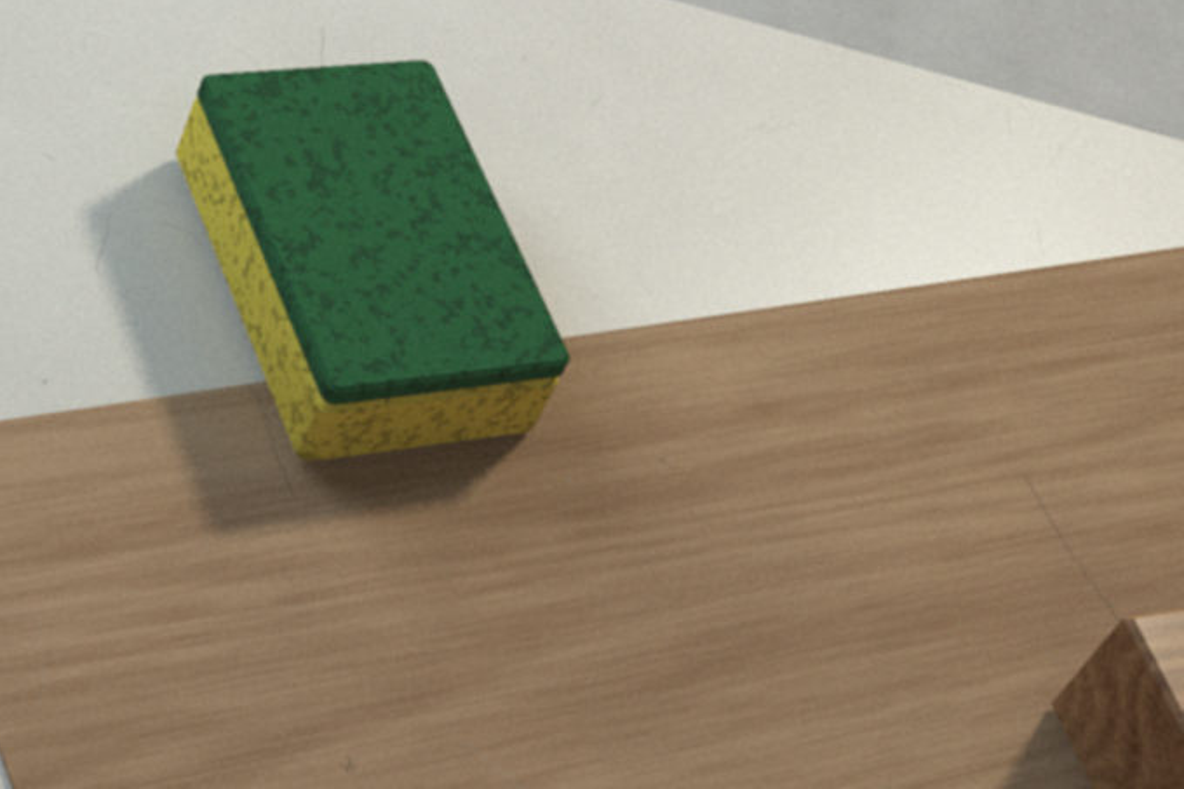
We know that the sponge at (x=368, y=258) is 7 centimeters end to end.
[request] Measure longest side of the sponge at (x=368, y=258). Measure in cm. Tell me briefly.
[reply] From what you told me, 7 centimeters.
